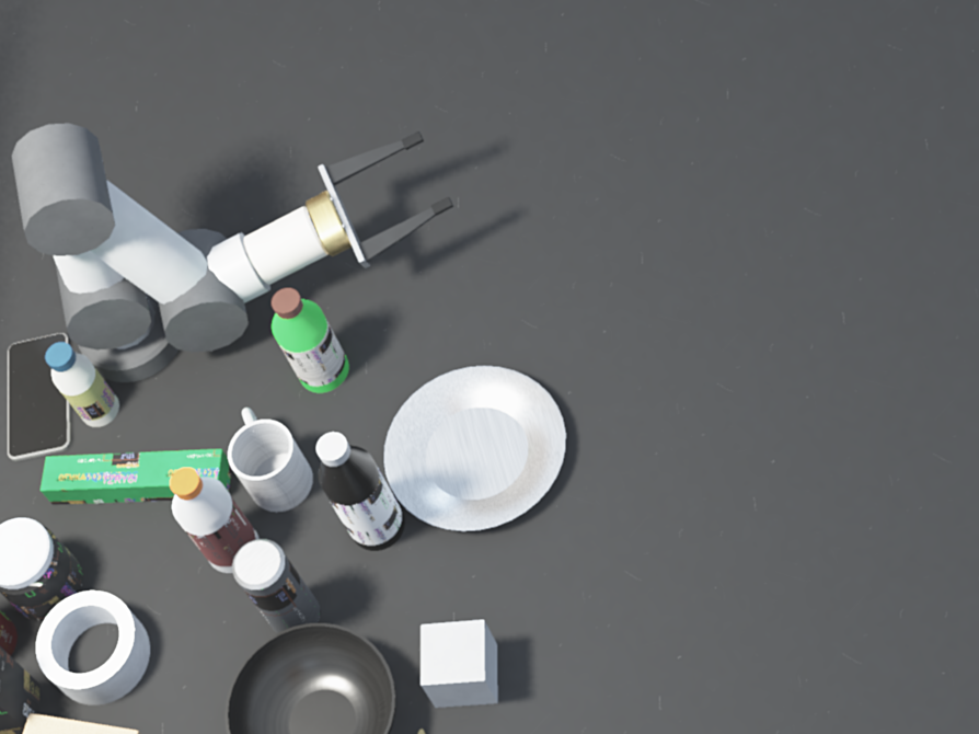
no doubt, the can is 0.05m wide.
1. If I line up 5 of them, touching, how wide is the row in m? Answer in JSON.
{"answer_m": 0.25}
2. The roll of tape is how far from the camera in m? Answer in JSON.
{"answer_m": 2.06}
